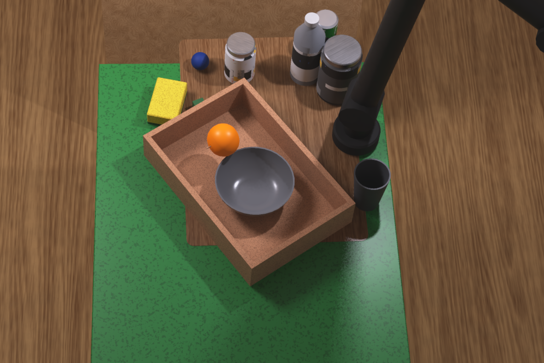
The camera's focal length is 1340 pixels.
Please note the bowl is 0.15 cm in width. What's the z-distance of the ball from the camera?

2.93 meters

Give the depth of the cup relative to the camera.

2.79 meters

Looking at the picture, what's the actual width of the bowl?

0.15 cm can't be right. It looks like about 0.15 meters.

